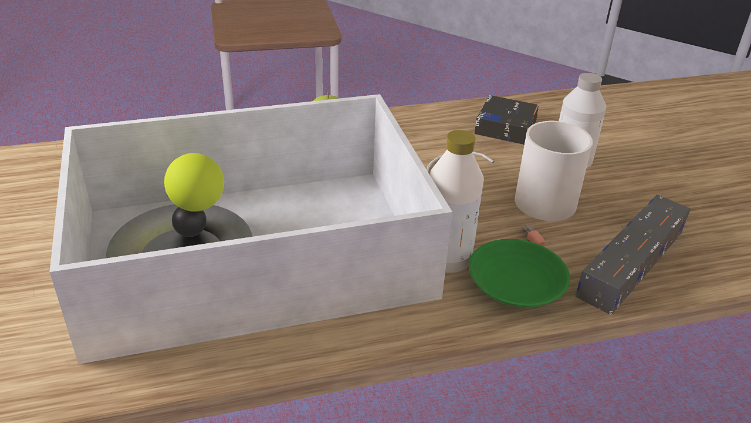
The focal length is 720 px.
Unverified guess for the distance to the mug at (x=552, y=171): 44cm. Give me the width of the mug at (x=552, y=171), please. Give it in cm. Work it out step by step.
Depth ≈ 89.8 cm
Endpoints: (521, 163), (583, 178)
Size in pixels = sqrt((583 - 521)^2 + (178 - 163)^2) = 64 px
Real size = depth * size in pixels / focal length = 89.8 * 64 / 720 = 8.0 cm
